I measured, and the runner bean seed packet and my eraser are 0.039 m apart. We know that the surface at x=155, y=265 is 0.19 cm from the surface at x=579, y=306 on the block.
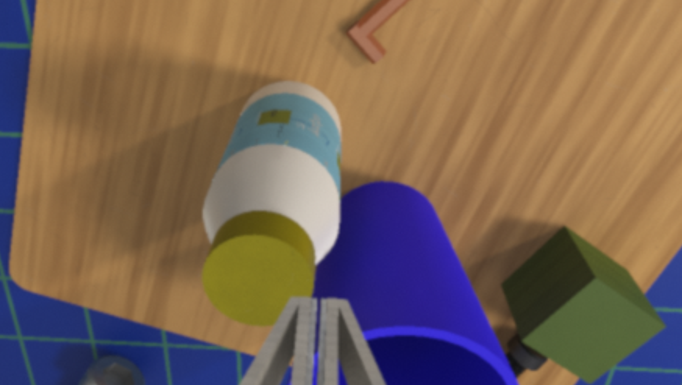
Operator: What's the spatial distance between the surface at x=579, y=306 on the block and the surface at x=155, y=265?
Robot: It looks closer to 0.189 m, so I'd double-check that 0.19 cm.
